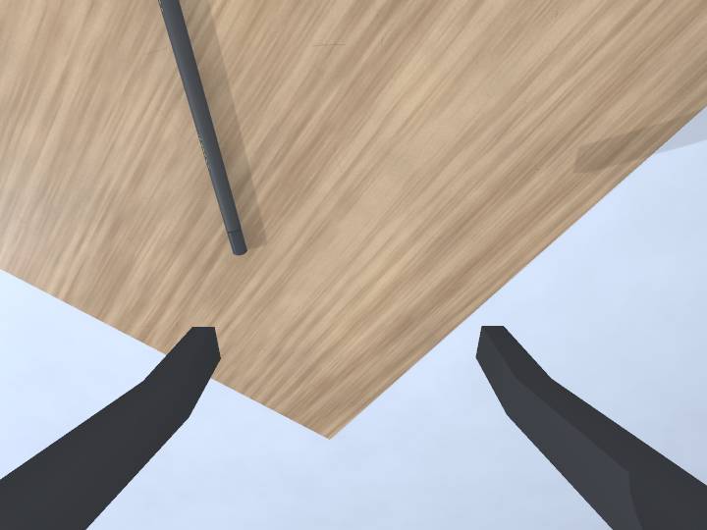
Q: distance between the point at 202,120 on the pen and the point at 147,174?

Roughly 4.5 centimetres

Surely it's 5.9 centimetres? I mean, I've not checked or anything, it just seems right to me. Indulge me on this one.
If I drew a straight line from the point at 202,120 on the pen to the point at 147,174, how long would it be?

Roughly 4.5 centimetres

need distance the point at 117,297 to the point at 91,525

Roughly 26.1 centimetres

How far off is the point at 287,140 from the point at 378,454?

Roughly 25.3 centimetres

